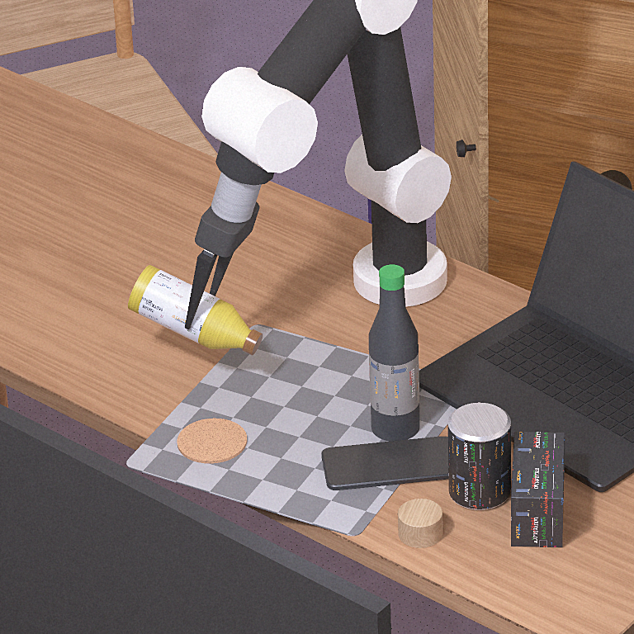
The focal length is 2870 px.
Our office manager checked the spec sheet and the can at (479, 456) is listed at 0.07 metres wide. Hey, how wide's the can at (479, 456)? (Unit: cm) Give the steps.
True span ≈ 7.0 cm (given)
No estimate is needed, so the answer is 7.0 cm.
